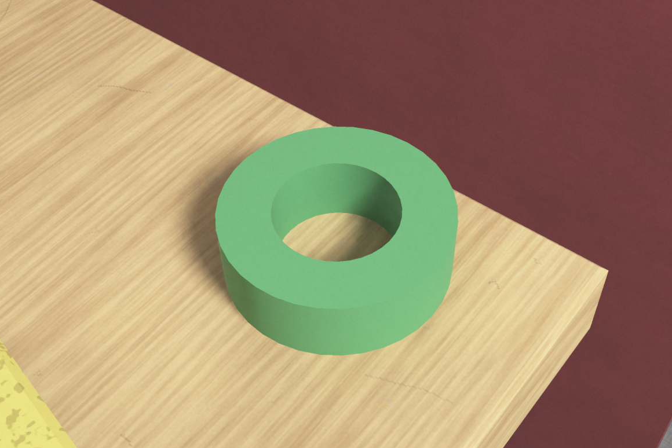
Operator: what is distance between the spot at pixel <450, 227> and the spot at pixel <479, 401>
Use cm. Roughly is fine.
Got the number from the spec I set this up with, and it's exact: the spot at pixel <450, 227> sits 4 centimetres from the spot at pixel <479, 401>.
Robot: 4 centimetres.
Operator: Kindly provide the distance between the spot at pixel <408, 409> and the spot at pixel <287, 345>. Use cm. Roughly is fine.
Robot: 3 centimetres.
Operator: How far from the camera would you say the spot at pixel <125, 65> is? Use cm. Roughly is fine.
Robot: 29 centimetres.
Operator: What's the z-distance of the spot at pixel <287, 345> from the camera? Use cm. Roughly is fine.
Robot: 22 centimetres.
